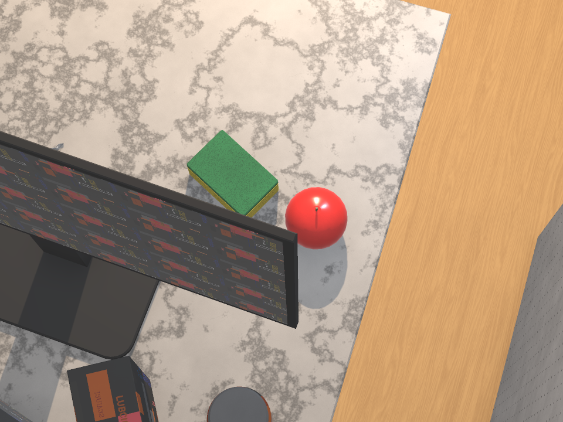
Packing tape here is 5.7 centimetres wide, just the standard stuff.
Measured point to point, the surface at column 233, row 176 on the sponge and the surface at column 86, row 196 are 41.6 centimetres apart.
